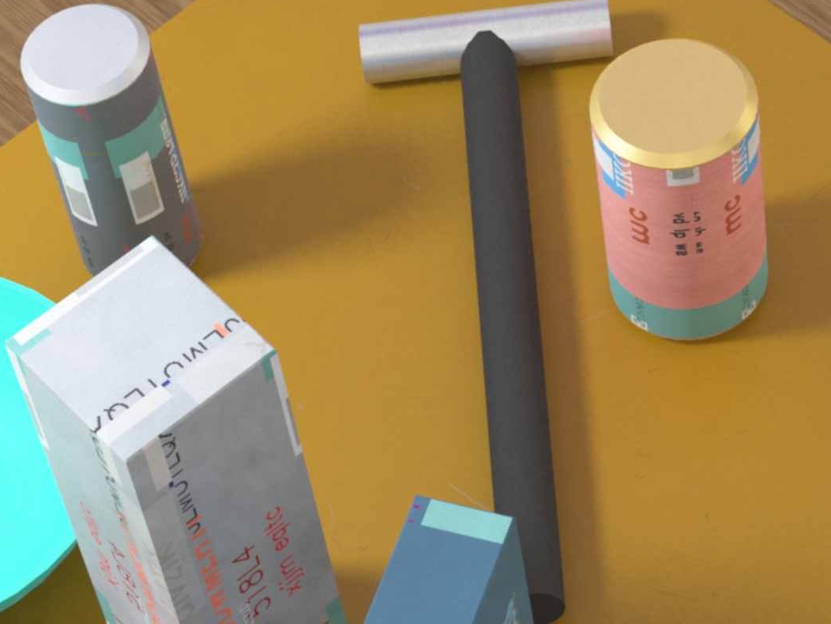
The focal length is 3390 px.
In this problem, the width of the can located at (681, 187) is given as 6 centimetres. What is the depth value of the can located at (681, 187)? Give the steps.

Real size = 6.0 cm, as given
Edge pixels: (600, 198), (762, 179)
Size in pixels = sqrt((762 - 600)**2 + (198 - 179)**2) = 163 px
Depth = focal length * real size / size in pixels = 3390 * 6.0 / 163 = 124.8 cm
